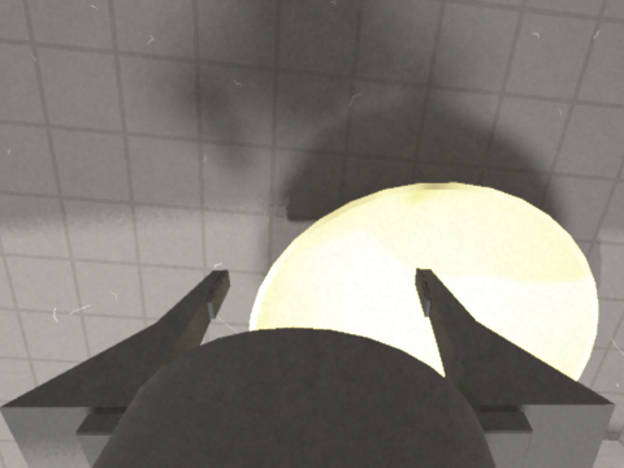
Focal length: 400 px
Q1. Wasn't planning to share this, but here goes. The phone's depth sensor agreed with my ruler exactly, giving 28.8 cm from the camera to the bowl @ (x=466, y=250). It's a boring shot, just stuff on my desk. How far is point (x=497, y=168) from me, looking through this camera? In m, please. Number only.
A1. 0.27

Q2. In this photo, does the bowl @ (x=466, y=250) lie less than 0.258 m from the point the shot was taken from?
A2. No

